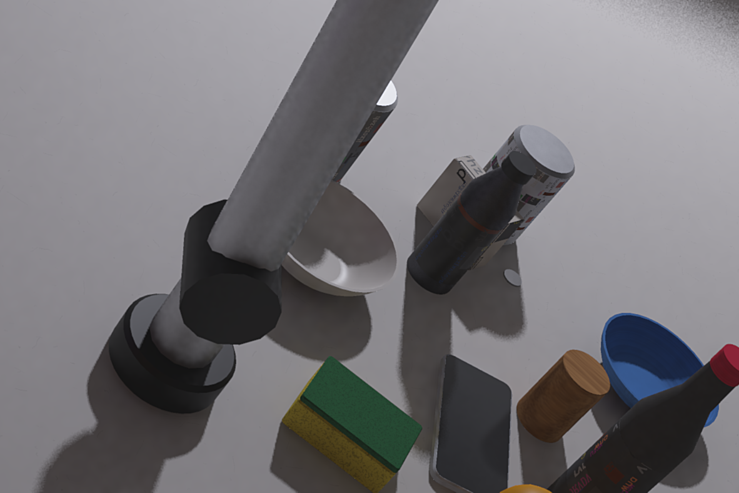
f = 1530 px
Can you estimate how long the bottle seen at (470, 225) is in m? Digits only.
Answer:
0.16
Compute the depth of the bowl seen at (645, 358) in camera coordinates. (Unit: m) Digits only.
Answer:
1.57
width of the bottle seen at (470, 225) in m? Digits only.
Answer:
0.05
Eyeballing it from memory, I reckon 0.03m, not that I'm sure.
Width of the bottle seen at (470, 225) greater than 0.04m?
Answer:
Yes
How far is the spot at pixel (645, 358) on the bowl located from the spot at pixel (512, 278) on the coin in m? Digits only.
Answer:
0.16
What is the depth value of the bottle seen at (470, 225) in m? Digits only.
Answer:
1.41
